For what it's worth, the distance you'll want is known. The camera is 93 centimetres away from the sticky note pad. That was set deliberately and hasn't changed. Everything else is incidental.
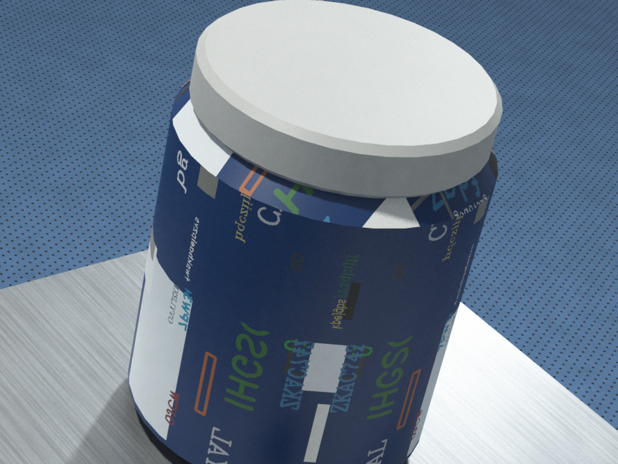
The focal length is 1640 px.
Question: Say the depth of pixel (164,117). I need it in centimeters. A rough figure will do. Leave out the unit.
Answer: 322

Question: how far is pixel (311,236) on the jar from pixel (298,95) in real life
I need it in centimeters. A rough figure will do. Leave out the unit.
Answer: 3

